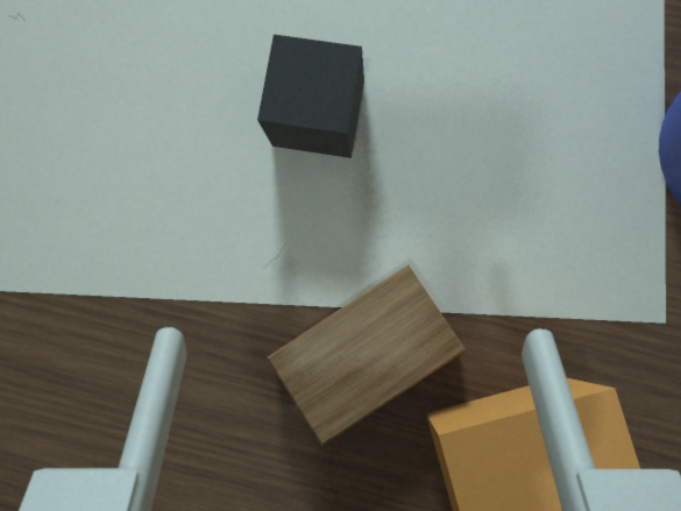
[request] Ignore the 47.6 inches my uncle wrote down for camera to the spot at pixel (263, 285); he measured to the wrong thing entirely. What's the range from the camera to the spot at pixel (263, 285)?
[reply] 9.2 inches
